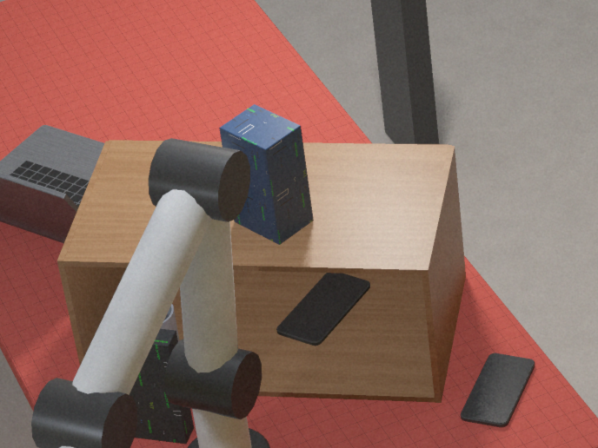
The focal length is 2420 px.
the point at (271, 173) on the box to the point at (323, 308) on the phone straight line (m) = 0.4
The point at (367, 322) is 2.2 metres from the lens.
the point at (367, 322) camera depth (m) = 2.2
